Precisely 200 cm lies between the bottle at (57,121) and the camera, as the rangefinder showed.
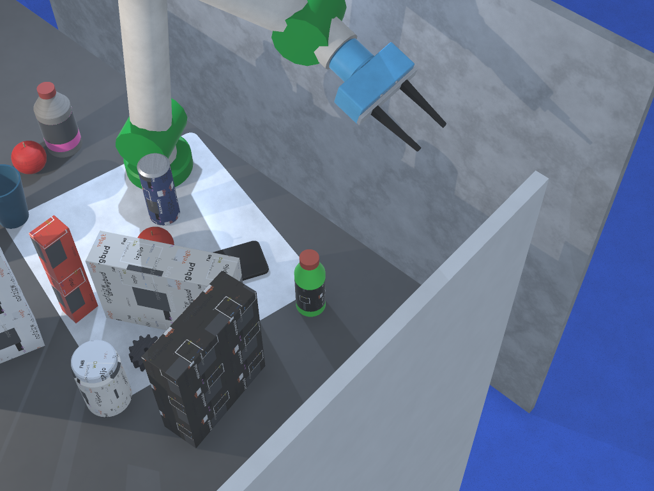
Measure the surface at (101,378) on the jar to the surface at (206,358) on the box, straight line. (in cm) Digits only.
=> 20.9
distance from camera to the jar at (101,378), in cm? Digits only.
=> 160.1
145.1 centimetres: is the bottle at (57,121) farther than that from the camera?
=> yes
